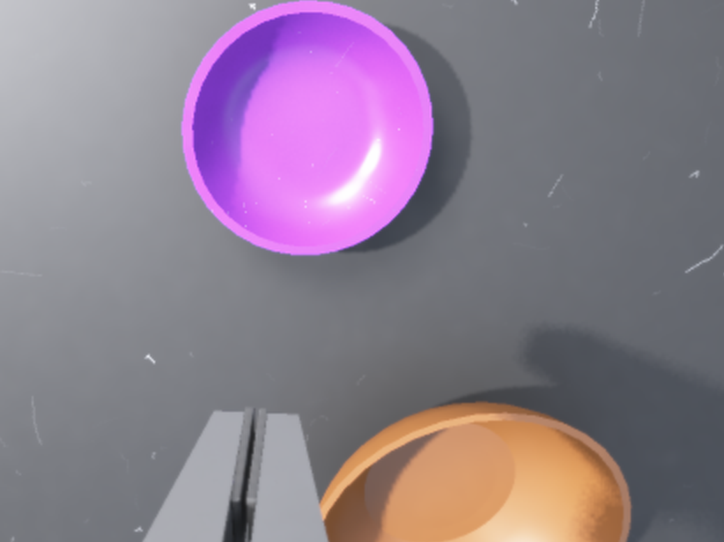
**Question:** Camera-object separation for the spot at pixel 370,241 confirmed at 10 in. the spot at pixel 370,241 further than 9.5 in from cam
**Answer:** yep

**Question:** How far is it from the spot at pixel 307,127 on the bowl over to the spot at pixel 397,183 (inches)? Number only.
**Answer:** 1.7

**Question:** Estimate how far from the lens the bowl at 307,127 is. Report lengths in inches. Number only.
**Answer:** 8.8

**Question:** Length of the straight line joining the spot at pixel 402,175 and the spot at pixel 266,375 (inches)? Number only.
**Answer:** 4.6

